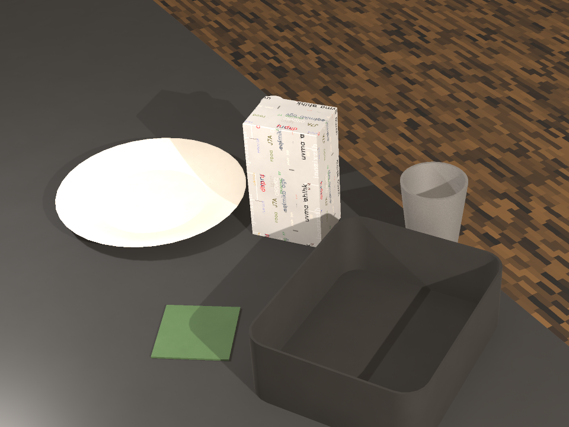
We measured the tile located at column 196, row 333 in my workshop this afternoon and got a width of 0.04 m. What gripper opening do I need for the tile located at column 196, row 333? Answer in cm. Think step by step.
True size ~ 4.0 cm, as given
So the width is 4.0 cm.
